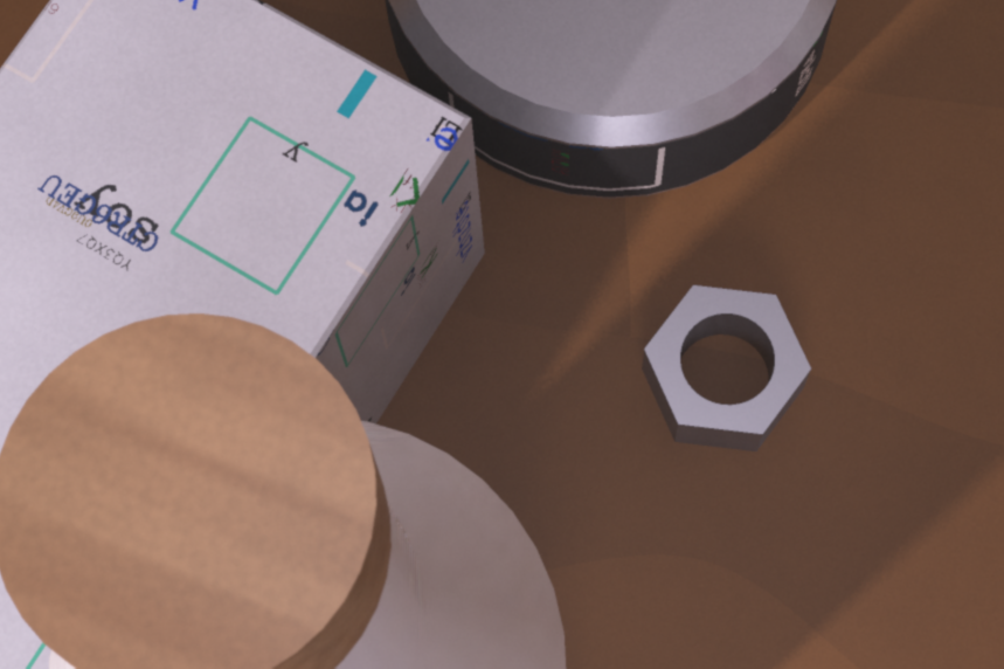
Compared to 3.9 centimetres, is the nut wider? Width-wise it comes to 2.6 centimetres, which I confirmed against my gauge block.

nope

